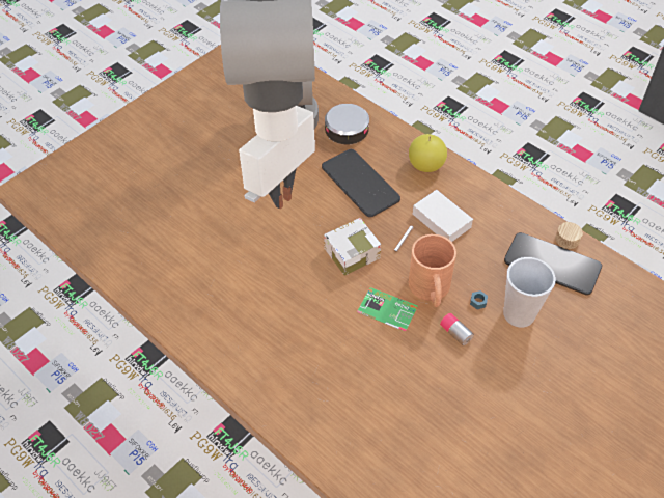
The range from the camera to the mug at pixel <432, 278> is 1.3 m.
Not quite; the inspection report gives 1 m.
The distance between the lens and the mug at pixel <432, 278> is 1 m.
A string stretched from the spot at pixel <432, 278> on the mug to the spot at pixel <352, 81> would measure 1.4 m.
